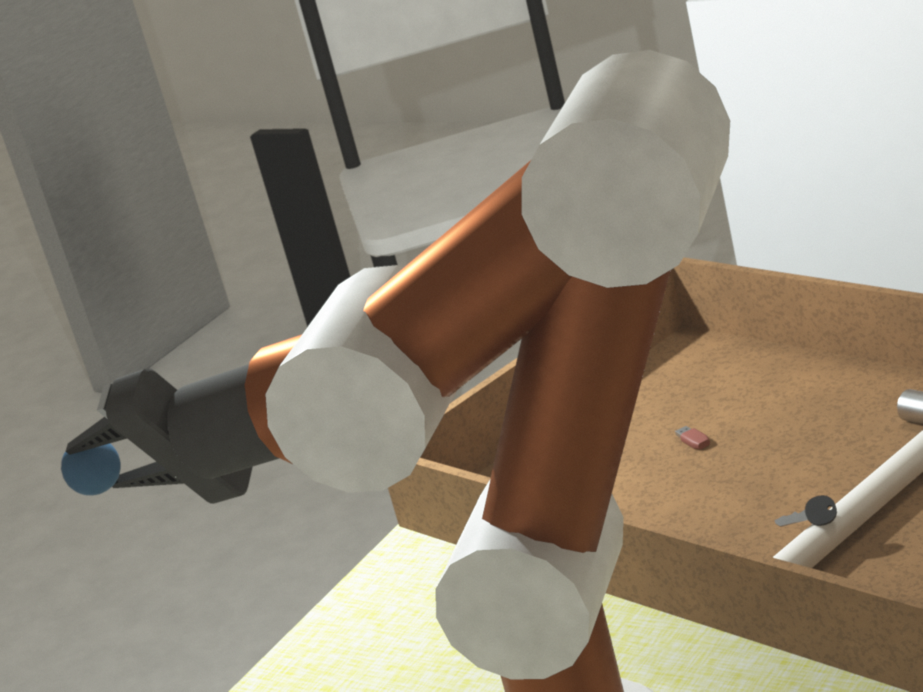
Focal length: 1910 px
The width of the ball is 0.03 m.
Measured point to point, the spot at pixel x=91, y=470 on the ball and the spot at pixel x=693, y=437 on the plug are 0.46 m apart.
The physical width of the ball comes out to 0.03 m.
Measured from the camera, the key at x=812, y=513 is 1.14 m away.
